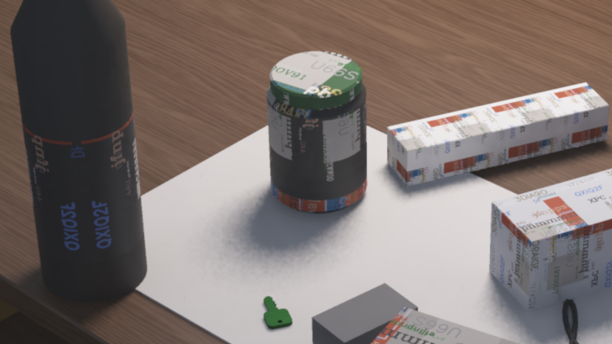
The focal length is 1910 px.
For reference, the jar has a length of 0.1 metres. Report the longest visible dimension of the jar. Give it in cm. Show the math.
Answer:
Real size ≈ 10.0 cm (your figure)
There's nothing to calculate: the length is 10.0 cm.
